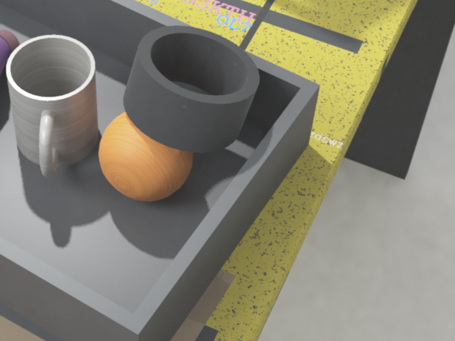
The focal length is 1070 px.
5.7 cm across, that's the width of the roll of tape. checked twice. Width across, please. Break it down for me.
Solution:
Actual span = 5.7 cm (given)
Answer: 5.7 cm
